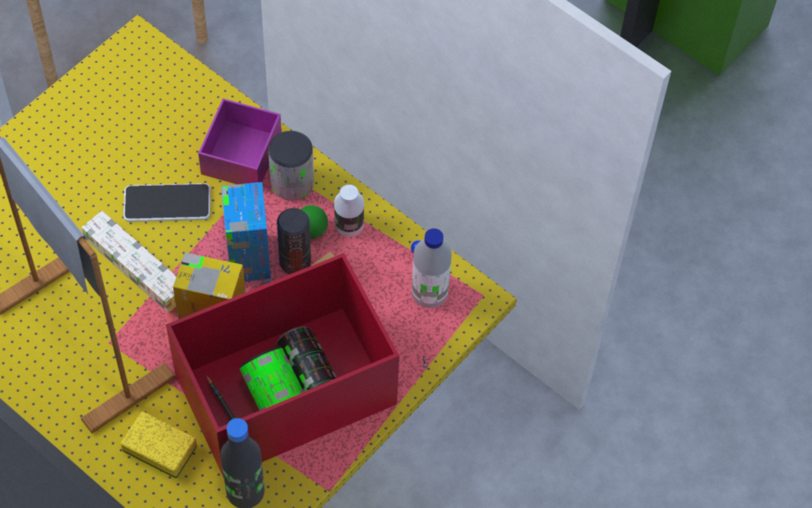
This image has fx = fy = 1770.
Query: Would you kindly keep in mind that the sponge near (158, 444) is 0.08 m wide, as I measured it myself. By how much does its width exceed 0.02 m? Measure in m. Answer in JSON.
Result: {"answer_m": 0.06}
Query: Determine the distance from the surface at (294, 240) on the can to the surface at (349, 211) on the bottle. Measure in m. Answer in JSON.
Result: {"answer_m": 0.15}
